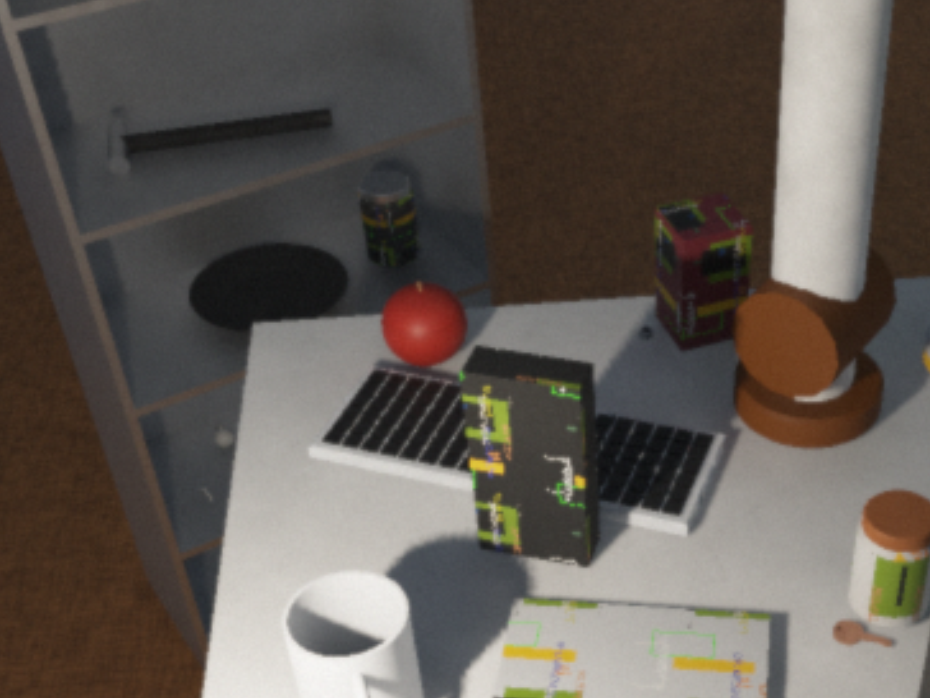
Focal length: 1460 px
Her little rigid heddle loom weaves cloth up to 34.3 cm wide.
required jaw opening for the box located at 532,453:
10.3 cm.
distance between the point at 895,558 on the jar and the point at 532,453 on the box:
29.6 cm.
